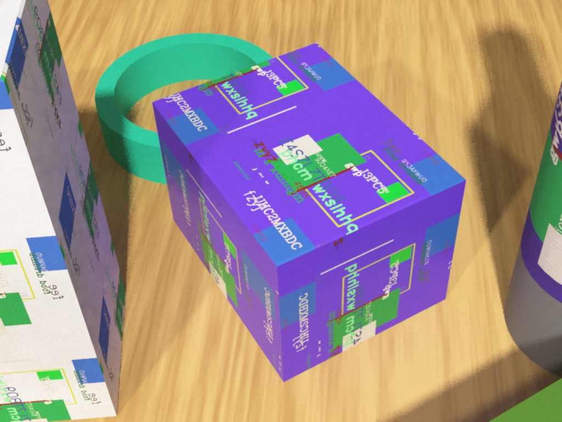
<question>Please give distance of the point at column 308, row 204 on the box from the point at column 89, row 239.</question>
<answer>77 mm.</answer>
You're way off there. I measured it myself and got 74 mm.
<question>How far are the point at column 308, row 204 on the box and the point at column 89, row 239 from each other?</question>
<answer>74 mm.</answer>
